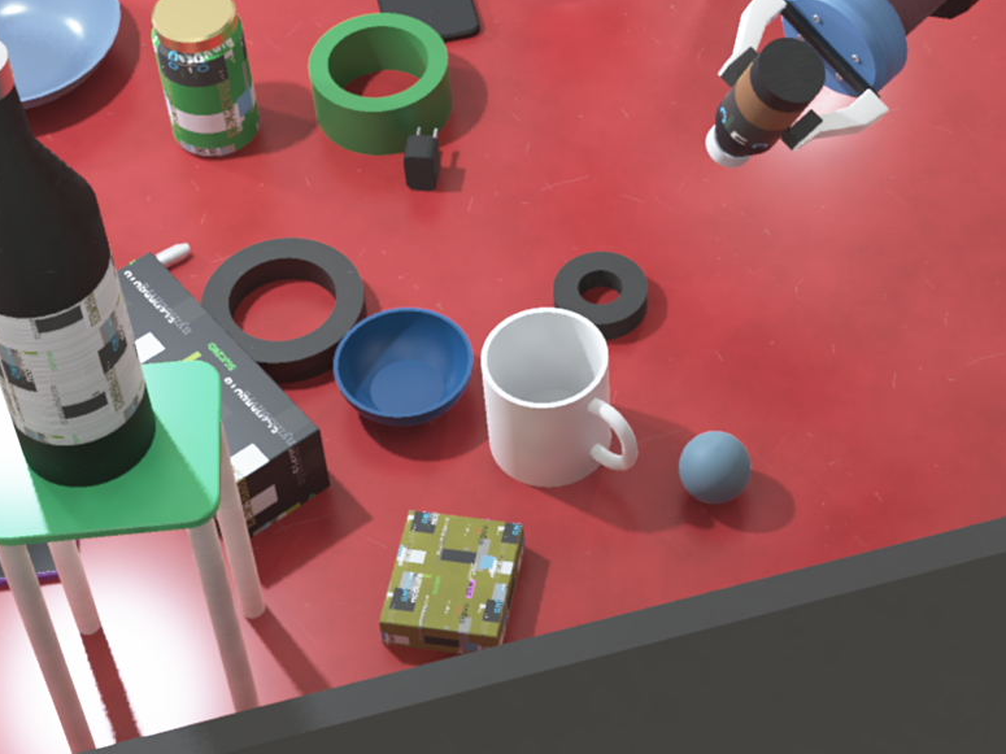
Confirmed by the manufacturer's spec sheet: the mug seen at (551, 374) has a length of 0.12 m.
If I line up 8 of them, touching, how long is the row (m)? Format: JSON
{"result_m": 0.96}
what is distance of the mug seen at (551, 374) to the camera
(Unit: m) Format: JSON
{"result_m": 1.79}
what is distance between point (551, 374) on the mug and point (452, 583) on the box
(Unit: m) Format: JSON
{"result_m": 0.19}
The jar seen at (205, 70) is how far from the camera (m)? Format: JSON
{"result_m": 1.87}
